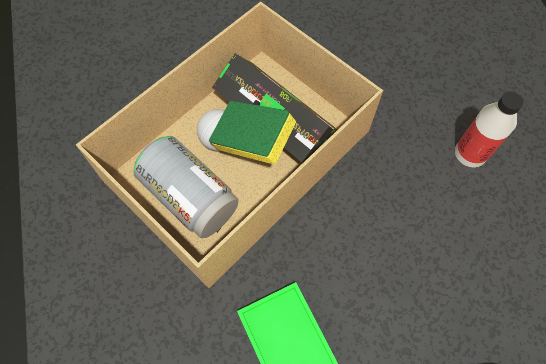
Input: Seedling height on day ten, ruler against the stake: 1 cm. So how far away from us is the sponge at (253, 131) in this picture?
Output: 69 cm
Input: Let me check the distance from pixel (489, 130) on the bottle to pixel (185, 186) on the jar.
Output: 45 cm
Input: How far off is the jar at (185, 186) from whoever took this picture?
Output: 66 cm
